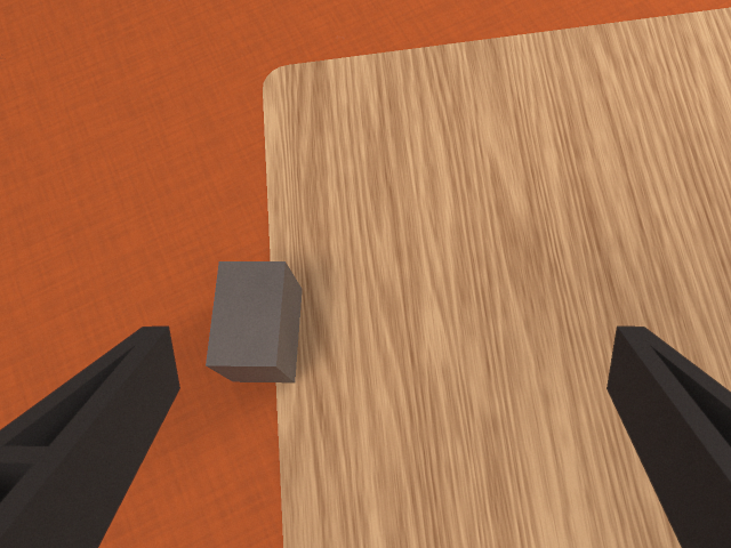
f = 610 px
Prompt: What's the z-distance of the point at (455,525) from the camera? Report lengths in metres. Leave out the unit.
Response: 0.237

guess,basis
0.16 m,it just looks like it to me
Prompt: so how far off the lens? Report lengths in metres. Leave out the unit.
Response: 0.237

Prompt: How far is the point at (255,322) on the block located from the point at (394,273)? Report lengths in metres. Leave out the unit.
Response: 0.069

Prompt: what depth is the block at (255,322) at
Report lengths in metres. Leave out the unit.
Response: 0.237

